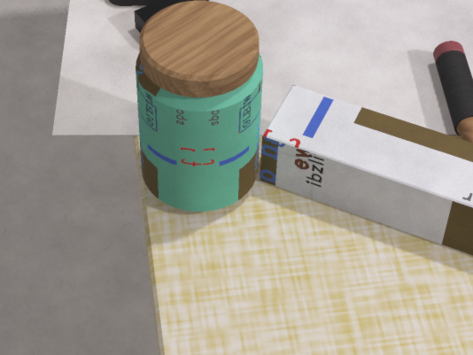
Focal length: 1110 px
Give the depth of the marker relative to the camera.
64.7 cm

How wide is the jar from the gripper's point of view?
6.3 cm

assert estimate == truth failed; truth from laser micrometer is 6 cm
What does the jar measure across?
6 cm

